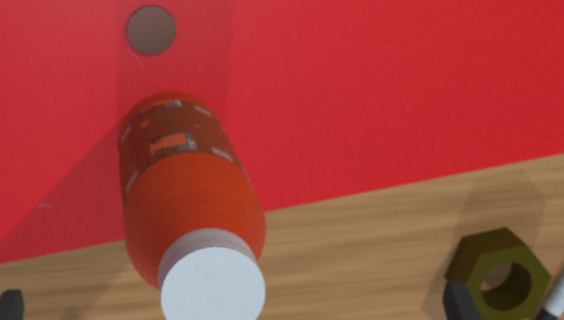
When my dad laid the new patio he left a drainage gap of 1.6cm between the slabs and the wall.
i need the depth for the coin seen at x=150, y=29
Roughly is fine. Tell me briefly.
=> The coin seen at x=150, y=29 sits 36cm from the camera.
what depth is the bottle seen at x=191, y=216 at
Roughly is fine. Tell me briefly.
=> The camera sees the bottle seen at x=191, y=216 at a depth of 26cm.
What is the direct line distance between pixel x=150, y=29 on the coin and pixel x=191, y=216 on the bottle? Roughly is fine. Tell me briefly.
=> The straight-line distance between pixel x=150, y=29 on the coin and pixel x=191, y=216 on the bottle is 12cm.
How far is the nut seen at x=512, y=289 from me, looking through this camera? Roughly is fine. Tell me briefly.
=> The camera is separated from the nut seen at x=512, y=289 by 43cm.
